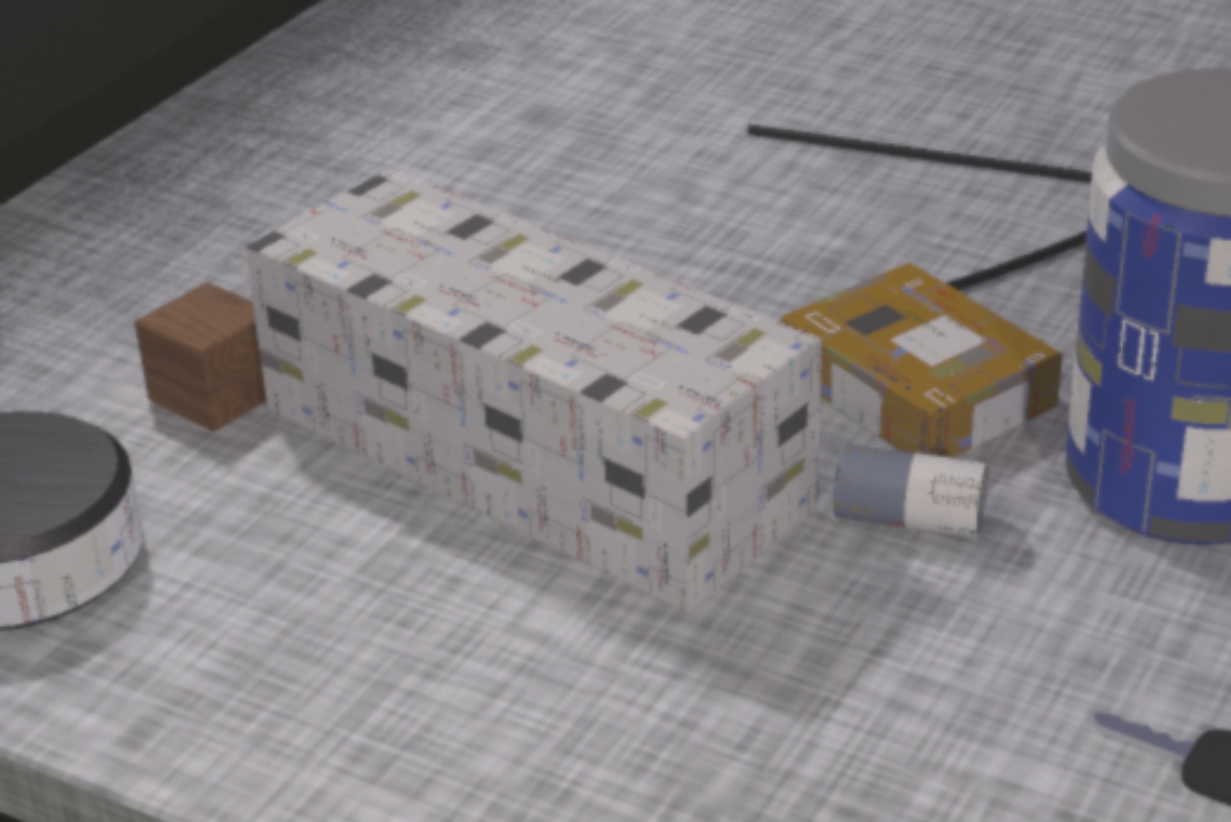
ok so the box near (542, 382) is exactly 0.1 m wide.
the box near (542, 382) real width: 0.1 m
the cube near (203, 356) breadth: 0.04 m
